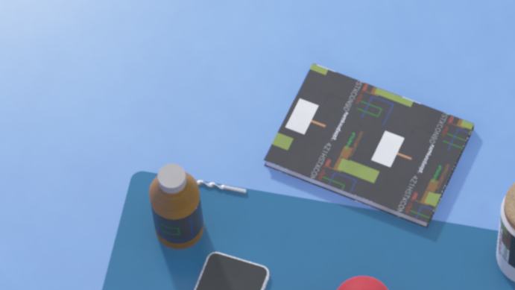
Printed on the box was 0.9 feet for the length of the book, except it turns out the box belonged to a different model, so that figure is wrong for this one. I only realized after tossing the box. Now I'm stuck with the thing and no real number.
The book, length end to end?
Roughly 0.7 feet at its longest.

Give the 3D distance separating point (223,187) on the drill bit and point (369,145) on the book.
About 0.6 feet apart.

